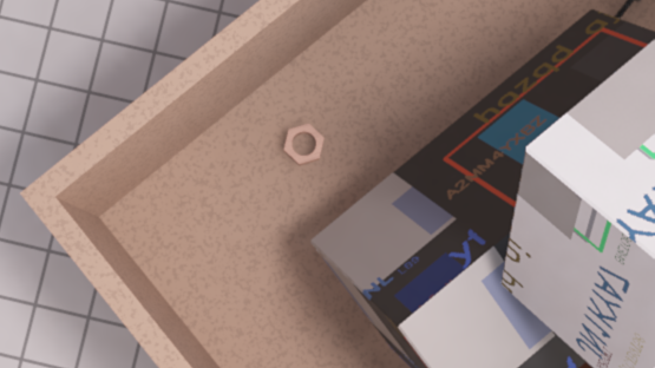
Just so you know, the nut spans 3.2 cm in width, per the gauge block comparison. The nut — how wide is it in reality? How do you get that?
Real size = 3.2 cm (your figure)
Answer: 3.2 cm
